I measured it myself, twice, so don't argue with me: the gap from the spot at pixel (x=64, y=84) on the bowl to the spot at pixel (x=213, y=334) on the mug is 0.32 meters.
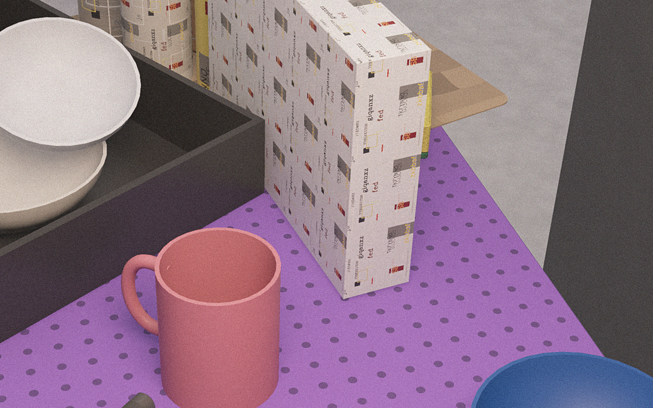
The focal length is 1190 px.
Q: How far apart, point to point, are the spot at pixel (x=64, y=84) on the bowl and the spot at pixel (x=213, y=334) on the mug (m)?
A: 0.32 meters
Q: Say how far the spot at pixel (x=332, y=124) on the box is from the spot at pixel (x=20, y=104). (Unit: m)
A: around 0.273 meters
